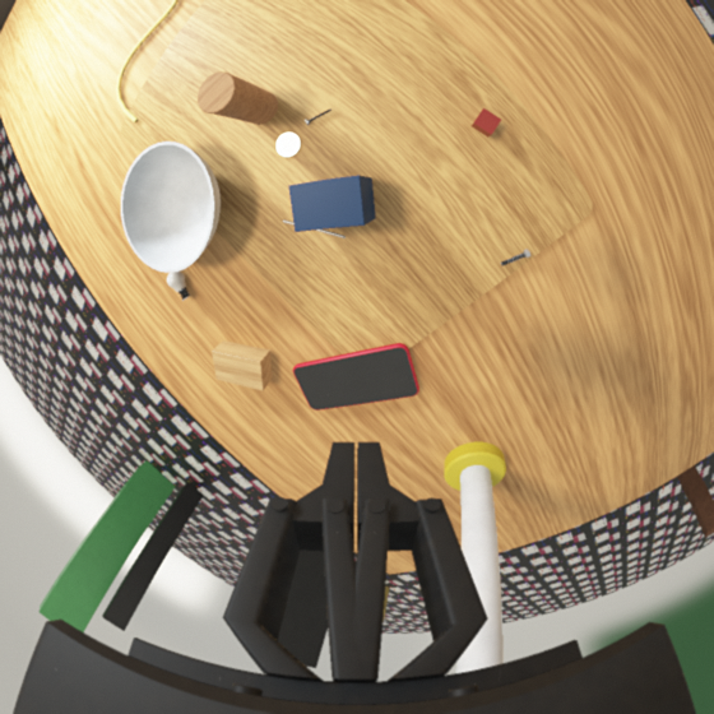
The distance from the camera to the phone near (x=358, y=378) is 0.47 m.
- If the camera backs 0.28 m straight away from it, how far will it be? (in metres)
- 0.75 m
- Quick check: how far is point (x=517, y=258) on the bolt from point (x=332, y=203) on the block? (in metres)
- 0.23 m
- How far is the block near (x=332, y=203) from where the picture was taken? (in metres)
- 0.29 m
